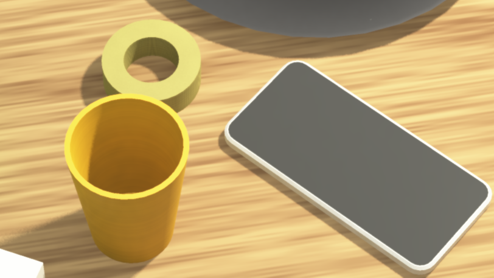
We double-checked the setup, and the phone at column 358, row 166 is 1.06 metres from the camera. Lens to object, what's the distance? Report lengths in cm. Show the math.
Depth = 106.0 cm (your figure)
So the depth is 106.0 cm.
